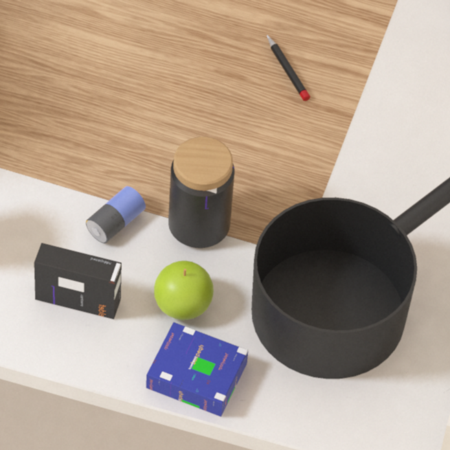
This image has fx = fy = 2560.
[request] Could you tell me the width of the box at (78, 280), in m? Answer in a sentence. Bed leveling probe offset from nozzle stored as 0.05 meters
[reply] The width across the box at (78, 280) works out to 0.09 meters.
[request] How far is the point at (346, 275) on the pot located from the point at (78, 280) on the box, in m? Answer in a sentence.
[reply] Going straight from the point at (346, 275) on the pot to the point at (78, 280) on the box covers 0.3 meters.
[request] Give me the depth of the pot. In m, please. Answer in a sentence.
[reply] The pot sits 2.76 meters from the camera.
